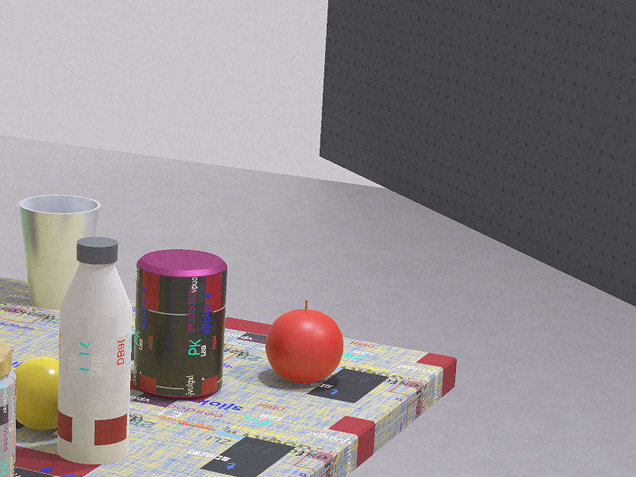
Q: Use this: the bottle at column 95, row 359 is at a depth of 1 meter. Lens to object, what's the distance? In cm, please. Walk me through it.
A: Distance ≈ 100.0 cm (as stated)
There's nothing to calculate: the depth is 100.0 cm.
